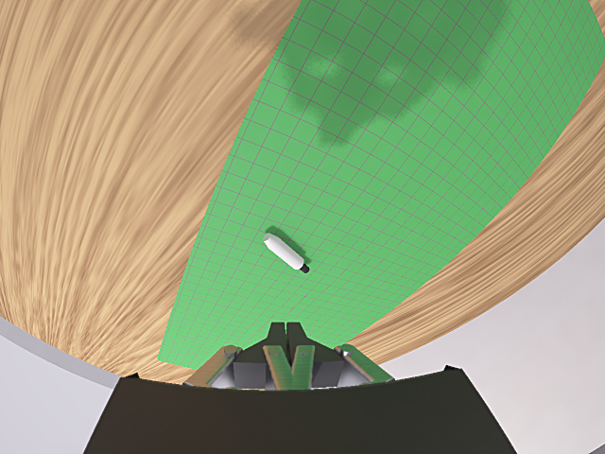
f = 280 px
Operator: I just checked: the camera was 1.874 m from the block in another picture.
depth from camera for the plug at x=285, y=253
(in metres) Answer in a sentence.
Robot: The camera is separated from the plug at x=285, y=253 by 0.184 m.
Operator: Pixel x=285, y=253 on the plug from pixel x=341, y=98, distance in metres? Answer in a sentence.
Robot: The Euclidean distance from pixel x=285, y=253 on the plug to pixel x=341, y=98 measures 0.103 m.
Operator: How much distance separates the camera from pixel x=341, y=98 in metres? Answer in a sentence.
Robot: In camera coordinates, pixel x=341, y=98 has a depth of 0.127 m.
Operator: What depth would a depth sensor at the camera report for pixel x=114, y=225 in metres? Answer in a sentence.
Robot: The z-distance from the camera to pixel x=114, y=225 is 0.166 m.
